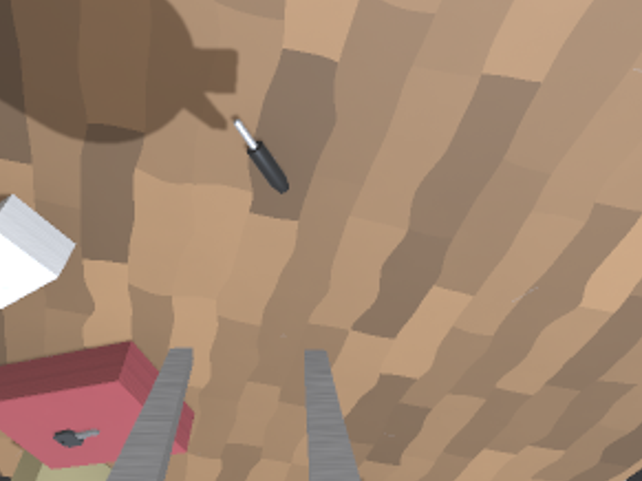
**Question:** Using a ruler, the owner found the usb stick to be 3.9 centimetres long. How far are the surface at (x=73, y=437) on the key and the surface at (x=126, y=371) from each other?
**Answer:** 8.9 centimetres

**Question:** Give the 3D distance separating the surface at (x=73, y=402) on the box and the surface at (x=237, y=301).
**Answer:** 14.7 centimetres

